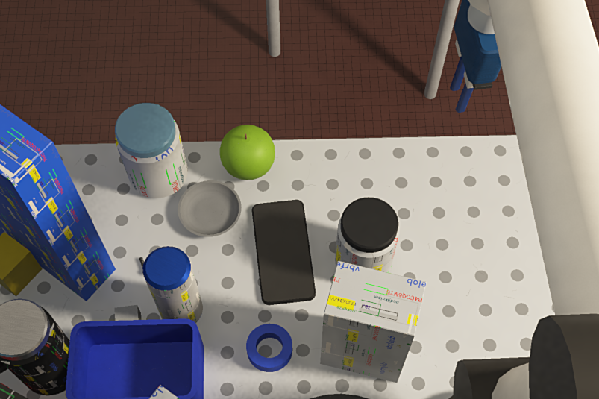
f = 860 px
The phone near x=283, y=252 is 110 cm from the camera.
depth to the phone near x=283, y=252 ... 110 cm
